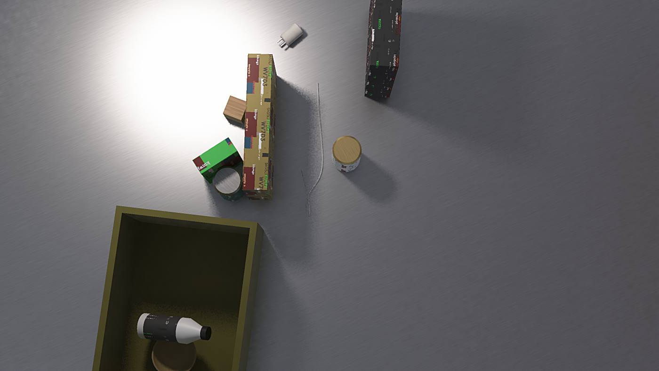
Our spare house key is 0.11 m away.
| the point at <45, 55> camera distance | 2.31 m |
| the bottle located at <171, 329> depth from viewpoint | 2.12 m |
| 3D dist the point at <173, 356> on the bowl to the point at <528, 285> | 0.83 m |
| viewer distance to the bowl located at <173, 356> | 2.19 m |
